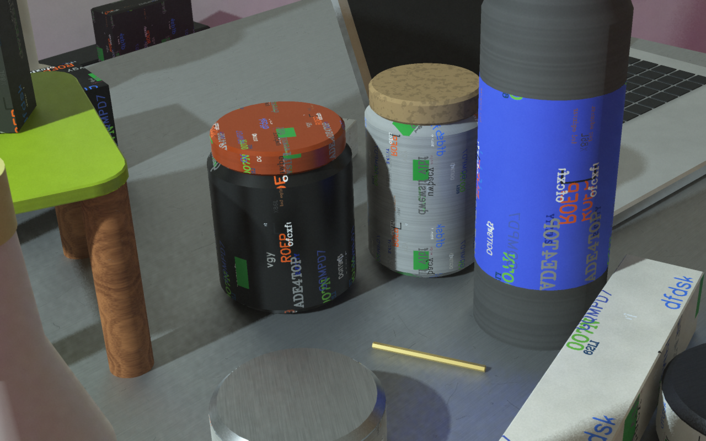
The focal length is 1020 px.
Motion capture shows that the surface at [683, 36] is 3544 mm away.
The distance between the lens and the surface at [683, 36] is 3544 mm.
